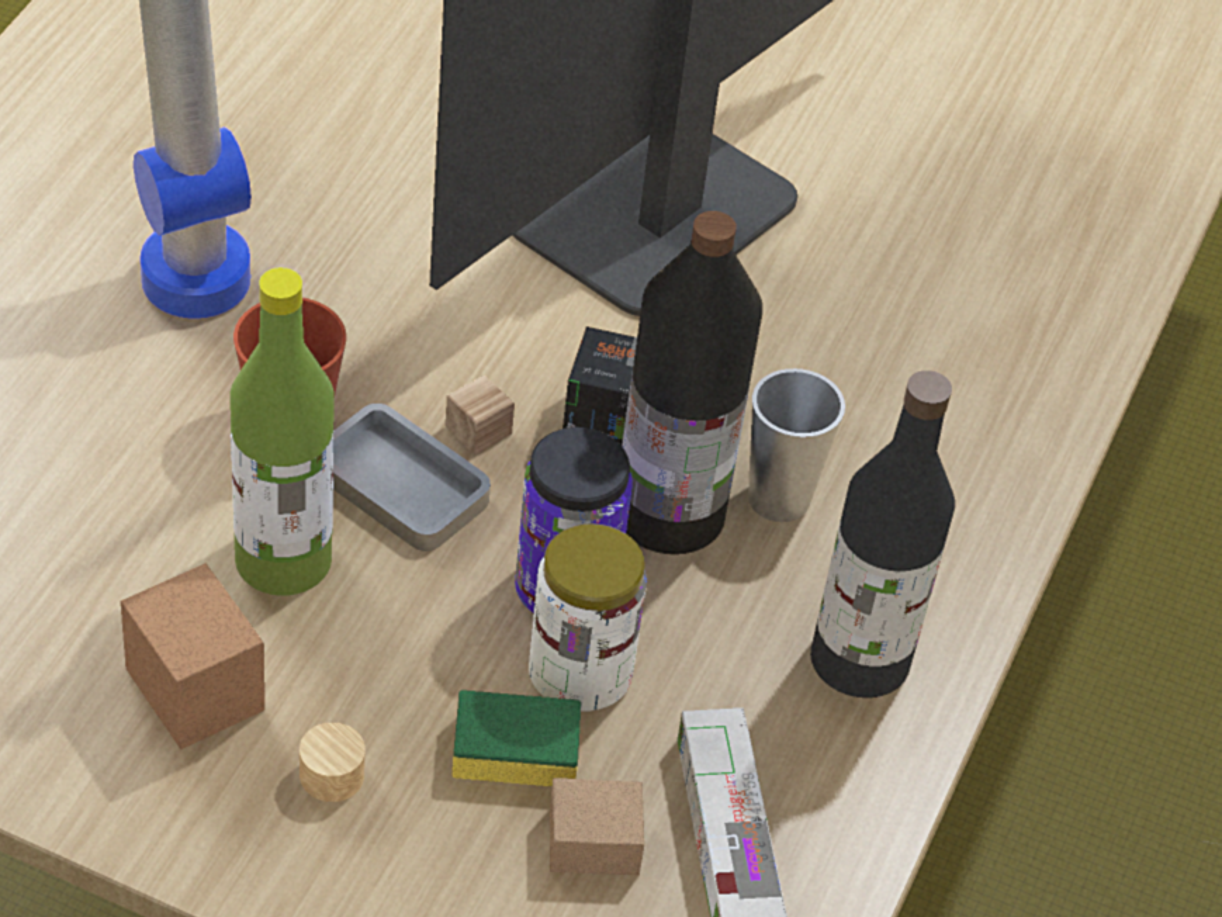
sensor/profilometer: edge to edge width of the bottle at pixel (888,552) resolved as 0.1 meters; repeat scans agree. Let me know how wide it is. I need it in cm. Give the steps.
Physical span = 10.0 cm (from the question)
Answer: 10.0 cm
